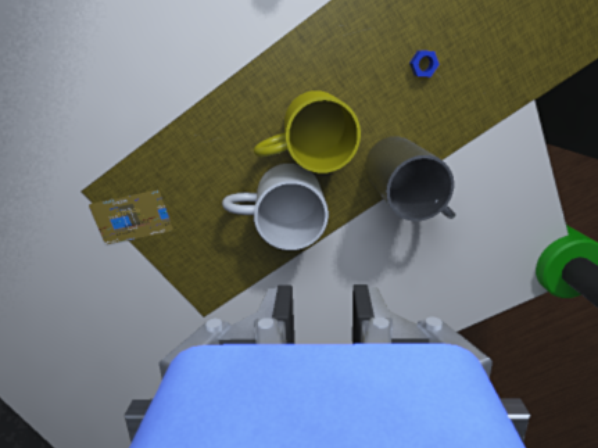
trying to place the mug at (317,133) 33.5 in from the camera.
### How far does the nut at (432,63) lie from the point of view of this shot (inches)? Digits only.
17.8

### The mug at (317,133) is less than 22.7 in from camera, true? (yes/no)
Yes.

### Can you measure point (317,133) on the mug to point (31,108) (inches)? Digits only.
12.3

